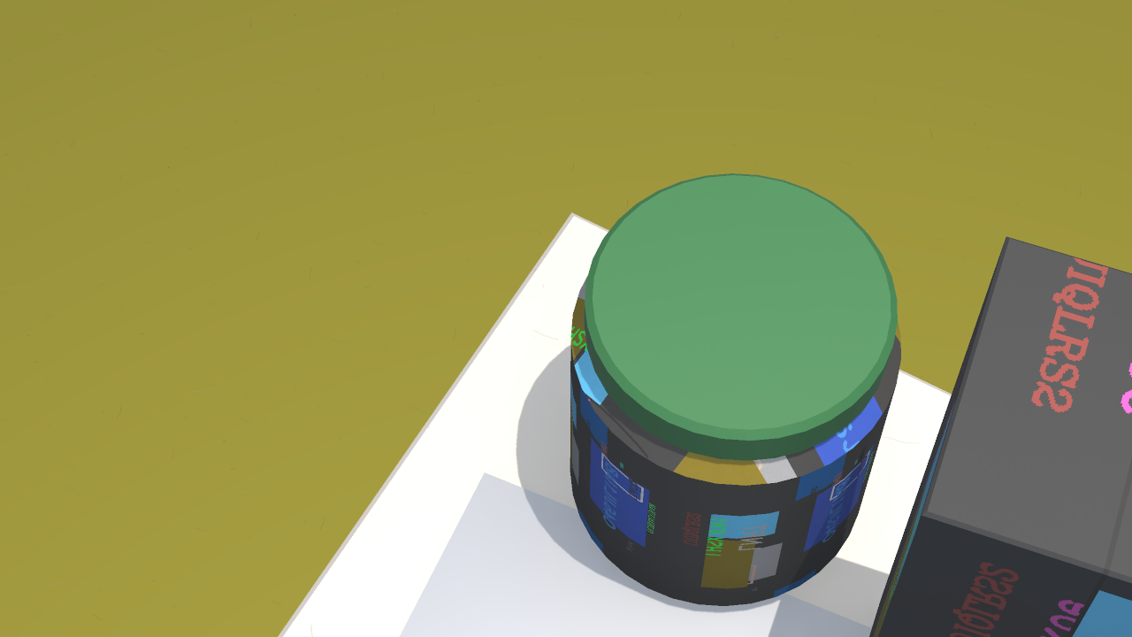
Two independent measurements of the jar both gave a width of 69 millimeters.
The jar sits 403 millimeters from the camera.
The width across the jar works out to 69 millimeters.
